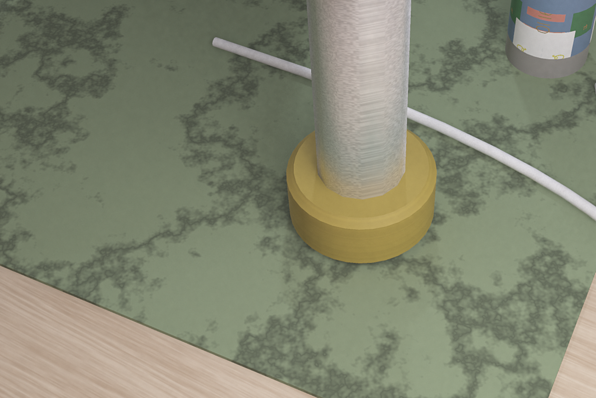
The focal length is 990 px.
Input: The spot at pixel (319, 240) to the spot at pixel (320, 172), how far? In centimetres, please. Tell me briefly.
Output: Roughly 3.4 centimeters.
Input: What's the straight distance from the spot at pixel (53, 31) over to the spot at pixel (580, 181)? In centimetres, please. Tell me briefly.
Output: Close to 34.2 centimeters.
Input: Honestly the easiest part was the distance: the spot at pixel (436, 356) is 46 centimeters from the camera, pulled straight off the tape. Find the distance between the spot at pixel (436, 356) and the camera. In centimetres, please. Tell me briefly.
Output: The stated value is 46 centimeters.
